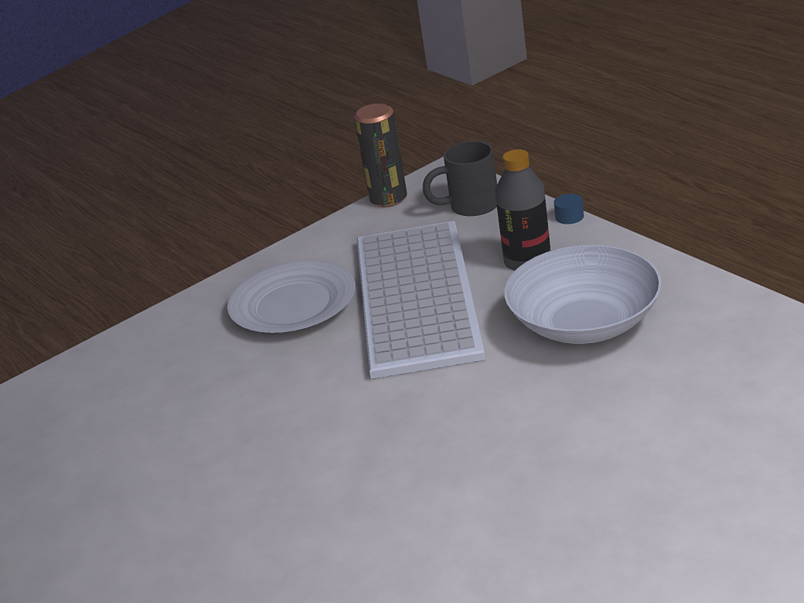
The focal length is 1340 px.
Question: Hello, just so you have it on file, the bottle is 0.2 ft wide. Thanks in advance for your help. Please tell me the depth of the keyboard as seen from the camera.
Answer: Around 5.6 ft

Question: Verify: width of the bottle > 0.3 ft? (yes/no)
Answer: No

